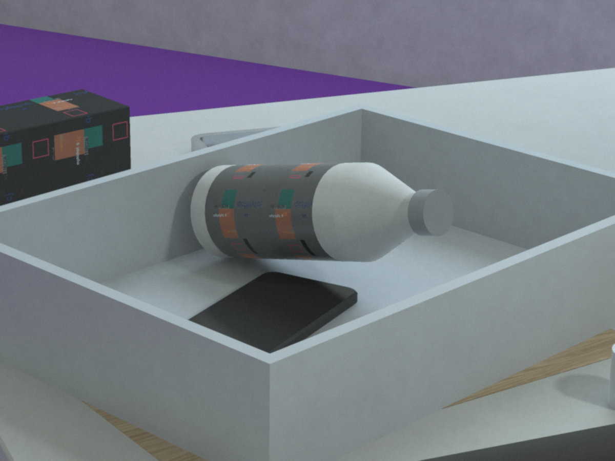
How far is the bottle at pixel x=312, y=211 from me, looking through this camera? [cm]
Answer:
118.7 centimeters, roughly.
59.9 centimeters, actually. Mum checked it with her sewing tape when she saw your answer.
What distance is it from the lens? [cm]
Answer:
It's 59.9 centimeters.
